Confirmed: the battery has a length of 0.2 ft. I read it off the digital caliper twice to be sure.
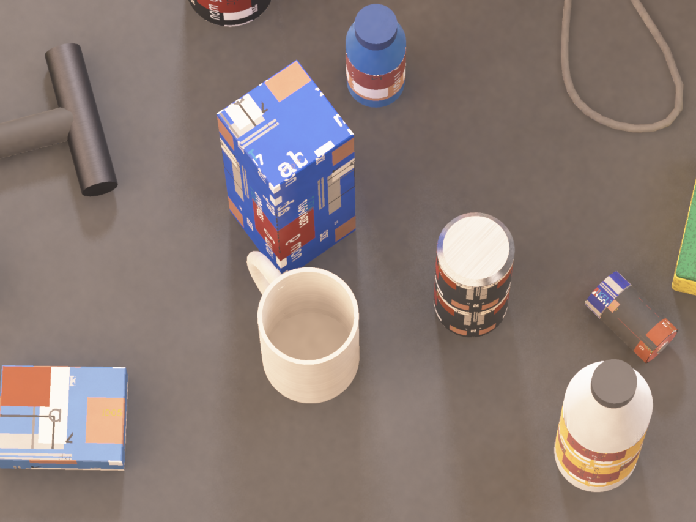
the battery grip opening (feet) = 0.1
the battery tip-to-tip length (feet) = 0.2
